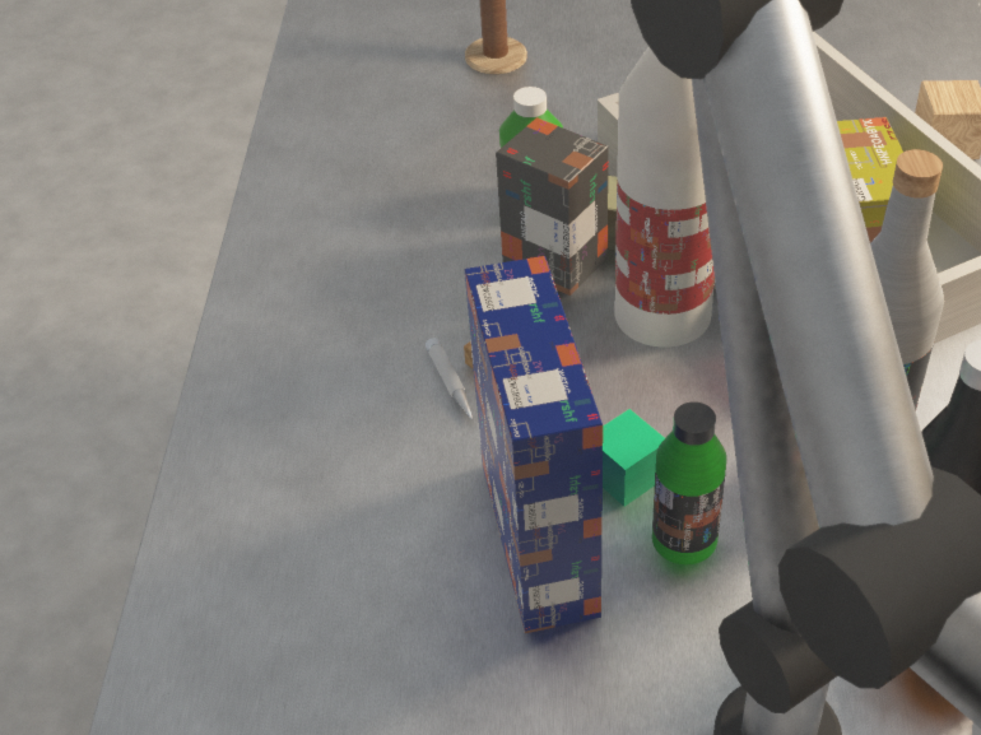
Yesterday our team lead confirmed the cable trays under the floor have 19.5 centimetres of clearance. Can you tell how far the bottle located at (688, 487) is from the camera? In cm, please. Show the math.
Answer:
Physical span ≈ 4.9 cm
Opposite edges: (655, 480), (723, 485)
Span in the image = √((723 − 655)² + (485 − 480)²) = 68 px
Focal length ≈ 1340 px
Depth = focal length × physical span / span in the image = 1340 × 4.9 / 68 = 96.6 cm
